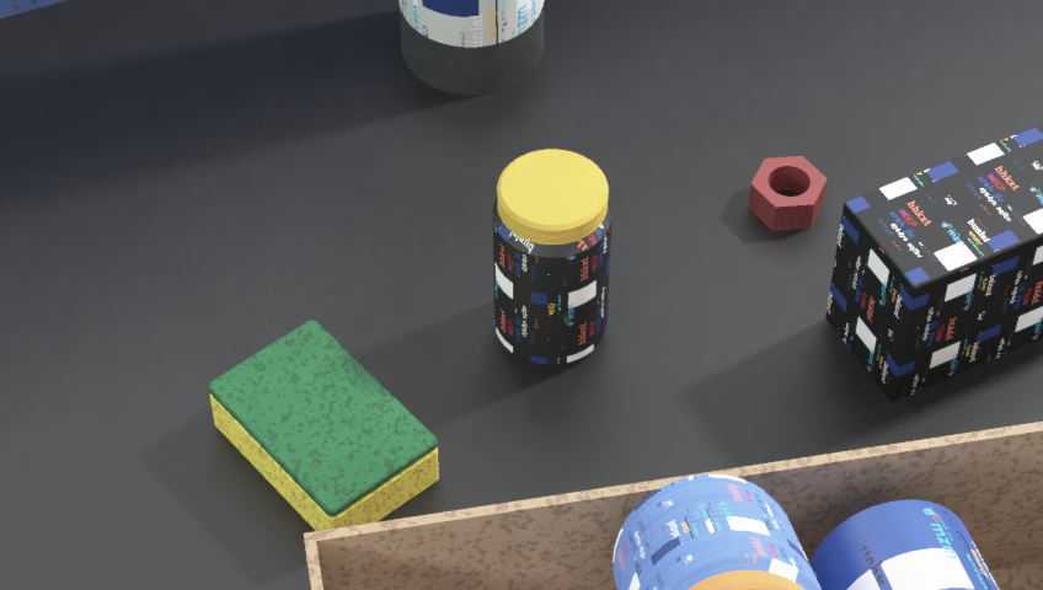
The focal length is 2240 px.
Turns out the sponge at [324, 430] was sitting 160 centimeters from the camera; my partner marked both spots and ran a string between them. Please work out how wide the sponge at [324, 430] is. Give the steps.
Distance from the camera = 160.0 cm (from the question)
Edges: (269, 482), (377, 379)
Size in pixels = √((377 - 269)² + (482 - 379)²) = 149 px
True size = distance from the camera · size in pixels / focal length = 160.0 · 149 / 2240 = 10.6 cm
